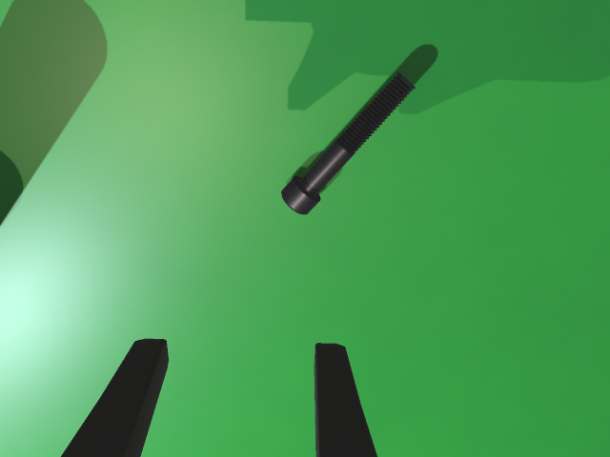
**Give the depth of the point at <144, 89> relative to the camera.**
17.8 centimetres.

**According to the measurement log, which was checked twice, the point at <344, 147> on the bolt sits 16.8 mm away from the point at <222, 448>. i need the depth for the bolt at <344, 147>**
17.8 centimetres.

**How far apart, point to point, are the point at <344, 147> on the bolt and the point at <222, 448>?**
About 16.8 centimetres, going by the photo. Is 16.8 mm a typo?

